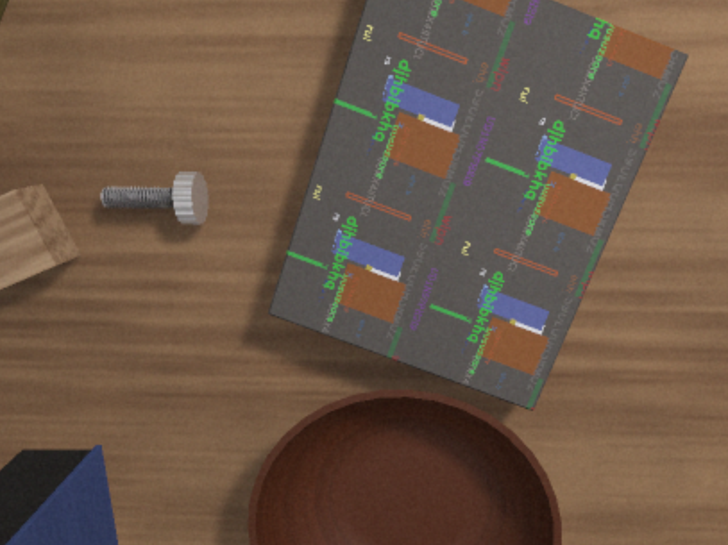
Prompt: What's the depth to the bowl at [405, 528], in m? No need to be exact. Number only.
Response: 0.34

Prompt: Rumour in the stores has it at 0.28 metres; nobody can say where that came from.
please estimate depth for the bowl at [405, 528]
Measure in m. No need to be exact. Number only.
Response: 0.34

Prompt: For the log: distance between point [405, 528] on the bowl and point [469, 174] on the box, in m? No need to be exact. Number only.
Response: 0.15

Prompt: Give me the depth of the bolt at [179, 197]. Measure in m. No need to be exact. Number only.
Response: 0.31

